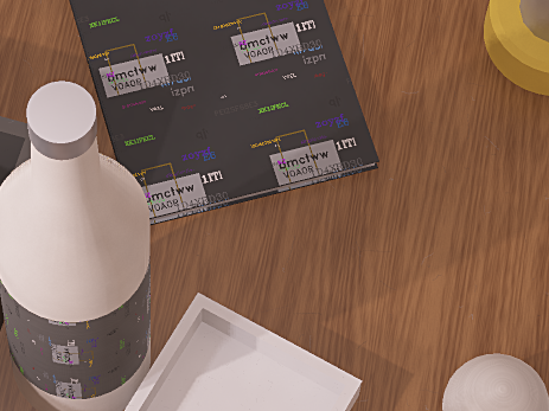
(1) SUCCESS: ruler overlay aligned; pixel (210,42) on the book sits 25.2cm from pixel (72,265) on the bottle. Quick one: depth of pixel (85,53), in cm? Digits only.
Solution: 113
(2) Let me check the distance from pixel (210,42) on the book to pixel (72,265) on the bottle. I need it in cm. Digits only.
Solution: 25.2
